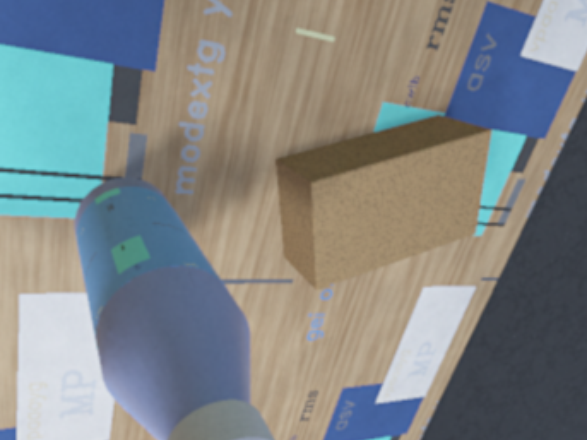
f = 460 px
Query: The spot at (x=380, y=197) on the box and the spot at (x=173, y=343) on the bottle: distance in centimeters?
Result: Around 16.7 cm, point to point.
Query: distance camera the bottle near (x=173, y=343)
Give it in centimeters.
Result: It's roughly 13.3 cm from the lens.
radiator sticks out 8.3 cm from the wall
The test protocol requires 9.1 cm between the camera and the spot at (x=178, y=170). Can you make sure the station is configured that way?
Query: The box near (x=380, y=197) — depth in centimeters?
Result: It's roughly 27 cm from the lens.
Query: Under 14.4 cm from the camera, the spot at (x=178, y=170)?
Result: nope
